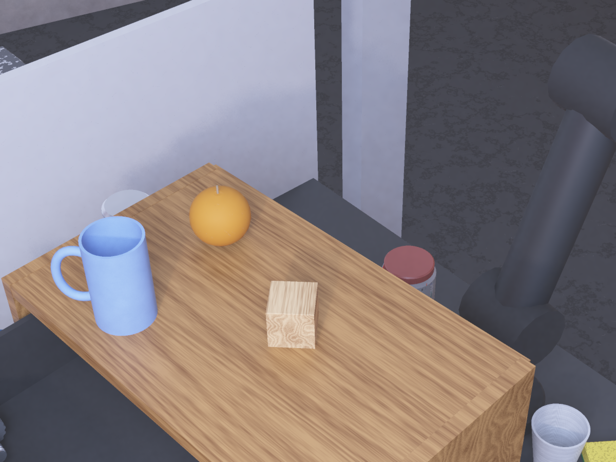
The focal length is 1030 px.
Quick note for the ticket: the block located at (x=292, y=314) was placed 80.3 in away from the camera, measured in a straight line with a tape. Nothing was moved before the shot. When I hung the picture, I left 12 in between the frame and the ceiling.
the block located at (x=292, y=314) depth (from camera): 80.3 in
